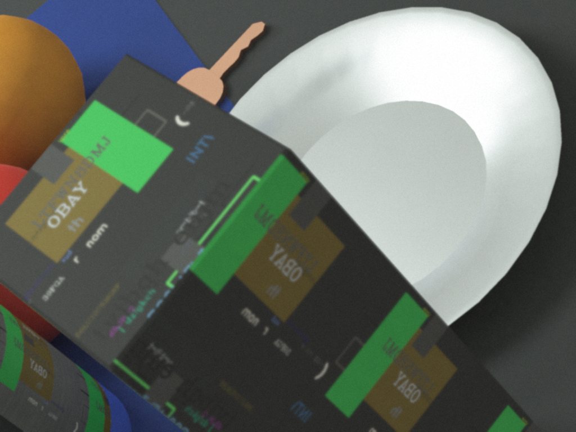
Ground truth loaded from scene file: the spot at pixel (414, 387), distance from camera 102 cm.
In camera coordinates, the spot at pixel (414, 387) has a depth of 102 cm.
